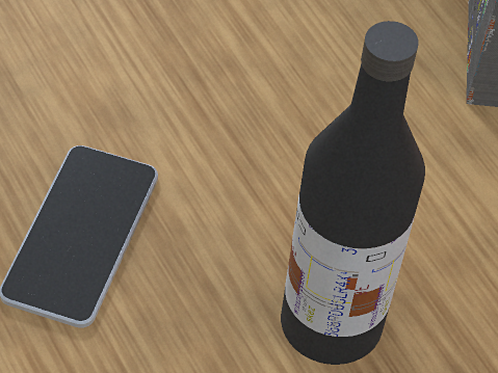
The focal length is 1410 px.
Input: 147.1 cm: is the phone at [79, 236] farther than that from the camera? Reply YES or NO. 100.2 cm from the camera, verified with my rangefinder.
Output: NO.
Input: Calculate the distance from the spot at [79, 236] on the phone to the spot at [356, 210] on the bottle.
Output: It comes to 25.7 cm.
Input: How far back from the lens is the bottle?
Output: 80.6 cm.
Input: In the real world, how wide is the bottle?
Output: 6.8 cm wide.
